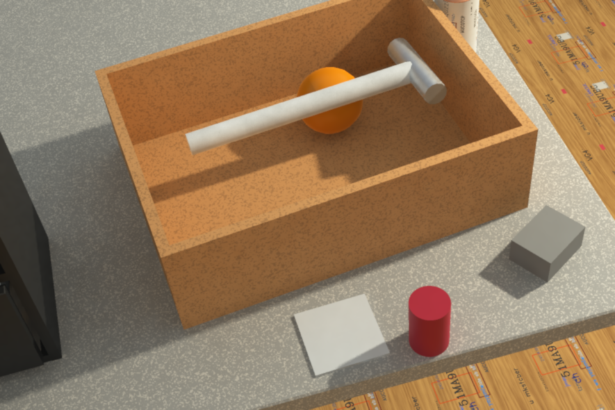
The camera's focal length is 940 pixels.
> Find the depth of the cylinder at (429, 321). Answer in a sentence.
The depth of the cylinder at (429, 321) is 88.5 centimeters.
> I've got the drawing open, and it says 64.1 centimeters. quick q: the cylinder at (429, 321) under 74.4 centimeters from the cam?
yes
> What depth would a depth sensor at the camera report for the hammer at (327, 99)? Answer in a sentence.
The camera is separated from the hammer at (327, 99) by 77.1 centimeters.
